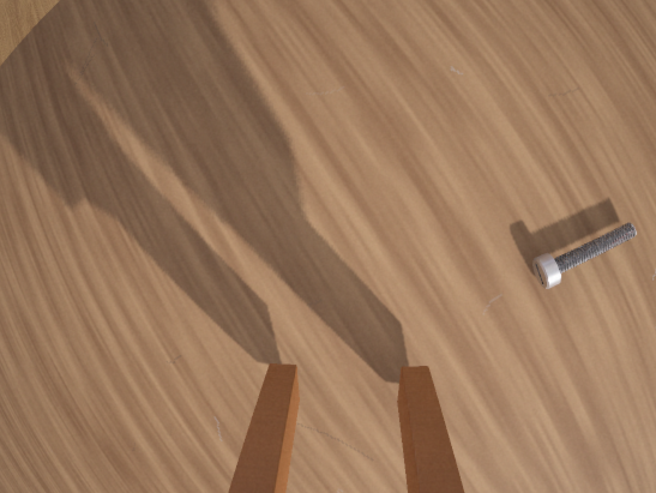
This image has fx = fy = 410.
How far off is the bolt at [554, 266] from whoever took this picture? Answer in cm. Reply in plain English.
Approximately 9.7 centimetres.

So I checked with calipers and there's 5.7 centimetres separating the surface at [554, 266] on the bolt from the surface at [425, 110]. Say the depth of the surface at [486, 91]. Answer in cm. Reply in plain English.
10.8 centimetres.

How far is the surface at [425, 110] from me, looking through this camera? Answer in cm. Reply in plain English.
The depth is 11.1 centimetres.

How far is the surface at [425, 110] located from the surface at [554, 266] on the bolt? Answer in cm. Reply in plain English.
Straight line: 5.7 centimetres.

